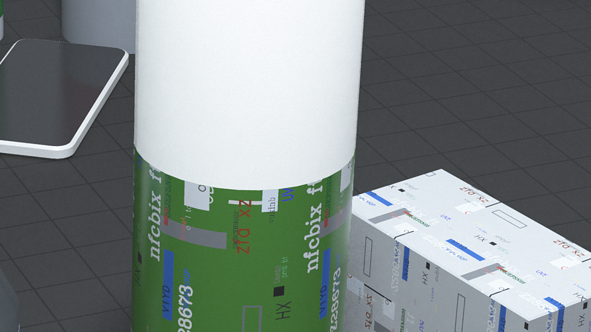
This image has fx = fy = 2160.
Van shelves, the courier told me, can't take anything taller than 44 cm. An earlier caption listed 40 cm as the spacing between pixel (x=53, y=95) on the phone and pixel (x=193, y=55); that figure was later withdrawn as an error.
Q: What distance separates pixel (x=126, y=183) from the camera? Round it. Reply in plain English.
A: About 116 cm from the camera.
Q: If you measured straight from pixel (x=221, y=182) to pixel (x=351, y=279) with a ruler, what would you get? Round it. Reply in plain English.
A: My estimate is 20 cm.
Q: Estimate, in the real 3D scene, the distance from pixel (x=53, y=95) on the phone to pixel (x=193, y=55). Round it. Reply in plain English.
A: It comes to 46 cm.
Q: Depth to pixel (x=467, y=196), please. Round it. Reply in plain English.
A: Roughly 101 cm from the viewpoint.
